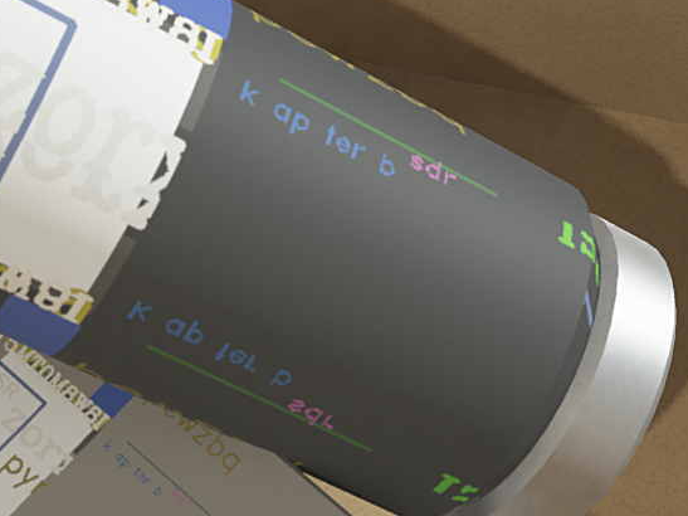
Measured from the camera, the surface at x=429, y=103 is 0.356 m away.
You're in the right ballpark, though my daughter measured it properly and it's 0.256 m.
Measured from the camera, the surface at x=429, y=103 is 0.256 m away.
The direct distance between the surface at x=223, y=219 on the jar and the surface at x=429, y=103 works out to 0.107 m.
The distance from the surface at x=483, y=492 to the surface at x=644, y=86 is 0.096 m.
